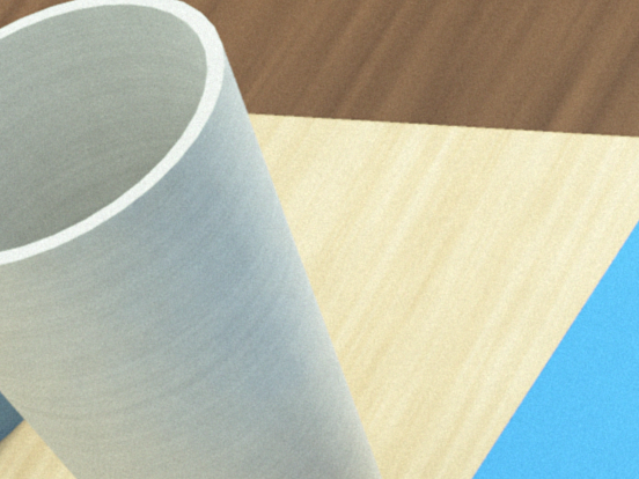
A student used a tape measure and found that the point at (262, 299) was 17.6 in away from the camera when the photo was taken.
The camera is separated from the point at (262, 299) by 17.6 in.
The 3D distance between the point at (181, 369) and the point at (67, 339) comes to 1 in.
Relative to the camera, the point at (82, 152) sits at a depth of 19.2 in.
